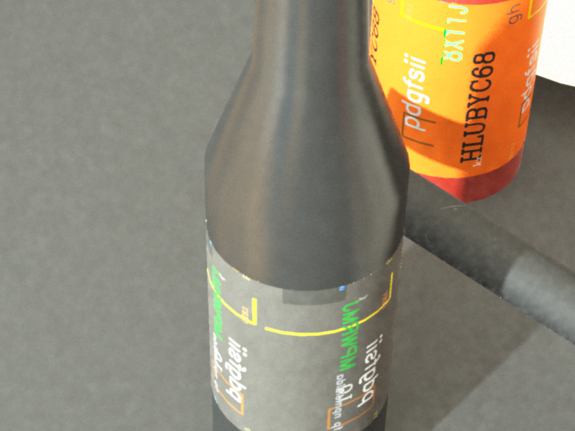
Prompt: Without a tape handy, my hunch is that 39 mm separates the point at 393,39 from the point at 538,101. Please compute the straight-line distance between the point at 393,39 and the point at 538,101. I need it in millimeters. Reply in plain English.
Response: That's roughly 117 mm.

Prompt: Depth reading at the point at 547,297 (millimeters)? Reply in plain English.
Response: About 526 mm from the camera.

